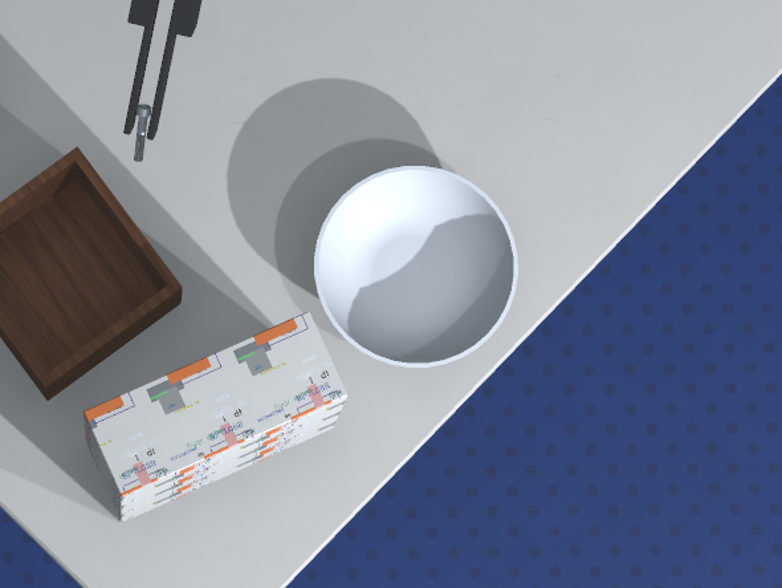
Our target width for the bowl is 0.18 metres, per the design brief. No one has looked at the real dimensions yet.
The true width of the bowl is 0.14 metres.
